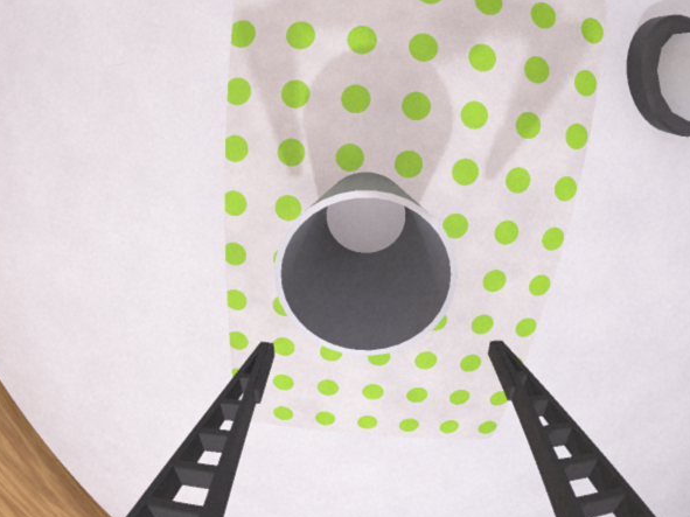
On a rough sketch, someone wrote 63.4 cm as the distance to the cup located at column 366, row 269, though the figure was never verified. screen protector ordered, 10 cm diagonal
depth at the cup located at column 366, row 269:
26.4 cm
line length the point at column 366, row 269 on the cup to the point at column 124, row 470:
42.2 cm
